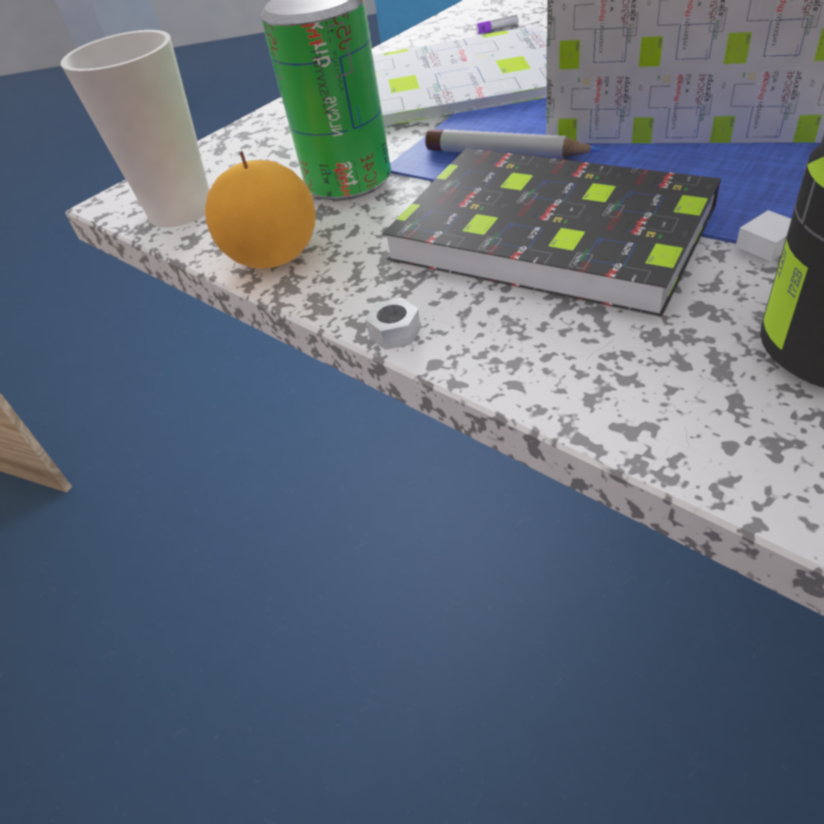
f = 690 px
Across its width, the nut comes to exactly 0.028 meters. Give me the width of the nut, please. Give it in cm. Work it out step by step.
Real size ~ 2.8 cm (from the question)
So the width is 2.8 cm.
